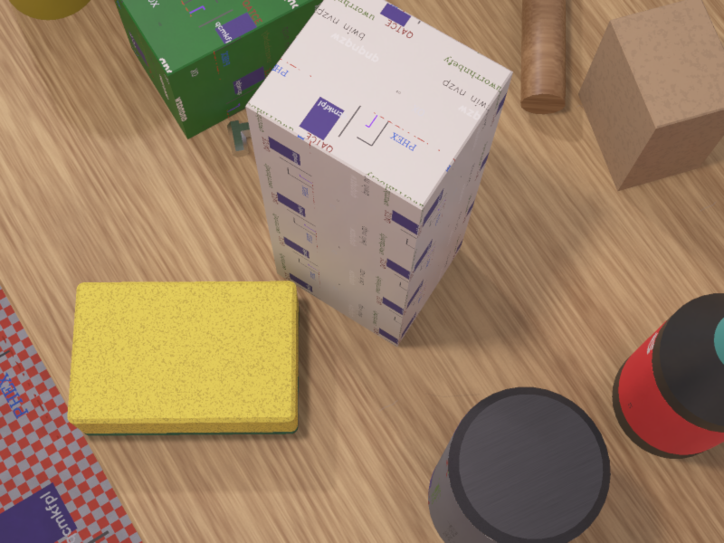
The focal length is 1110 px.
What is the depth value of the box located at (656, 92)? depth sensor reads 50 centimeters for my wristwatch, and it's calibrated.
54.2 centimeters.
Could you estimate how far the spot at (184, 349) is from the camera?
54.5 centimeters.
